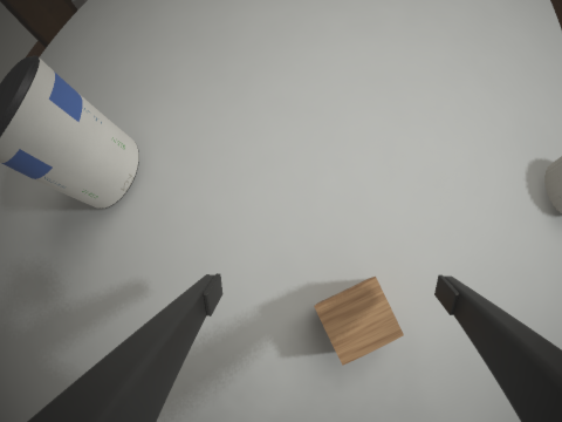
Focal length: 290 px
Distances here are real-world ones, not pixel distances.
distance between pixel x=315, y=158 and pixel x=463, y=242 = 11.1cm.
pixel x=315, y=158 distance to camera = 18.6cm.
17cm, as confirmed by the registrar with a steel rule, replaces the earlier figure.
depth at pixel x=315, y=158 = 17cm.
